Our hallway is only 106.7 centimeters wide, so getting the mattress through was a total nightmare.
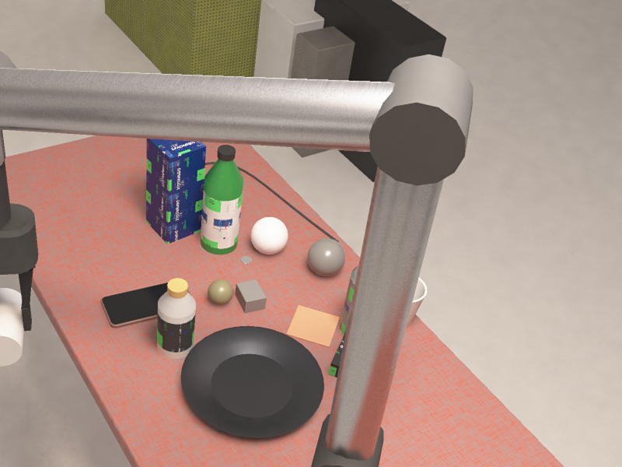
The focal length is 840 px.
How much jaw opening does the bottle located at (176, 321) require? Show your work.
Depth ≈ 127.0 cm
Edge pixels: (157, 317), (194, 319)
Size in the image = √((194 - 157)² + (319 - 317)²) = 37 px
Real size = depth × size in the image / focal length = 127.0 × 37 / 840 = 5.6 cm
